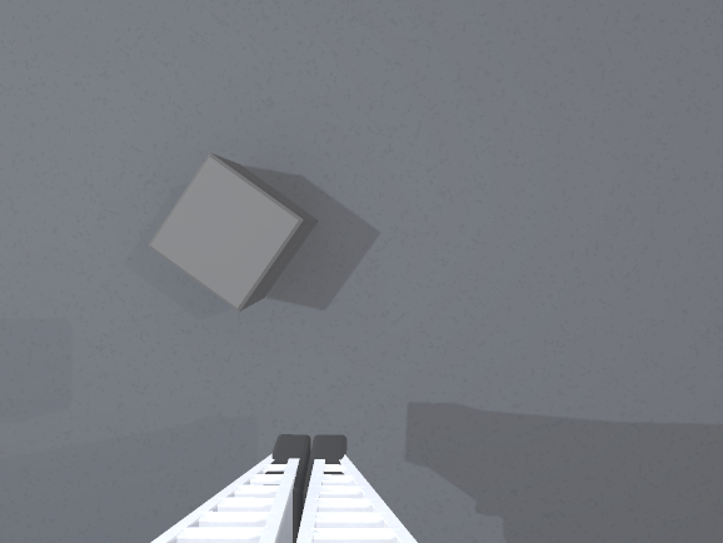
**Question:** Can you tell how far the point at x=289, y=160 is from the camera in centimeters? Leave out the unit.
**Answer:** 17.2

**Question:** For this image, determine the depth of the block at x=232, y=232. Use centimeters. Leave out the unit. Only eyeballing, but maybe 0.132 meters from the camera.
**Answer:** 14.4

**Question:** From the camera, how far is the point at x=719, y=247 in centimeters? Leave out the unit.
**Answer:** 16.6

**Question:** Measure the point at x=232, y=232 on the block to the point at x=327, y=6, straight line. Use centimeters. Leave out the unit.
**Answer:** 7.9

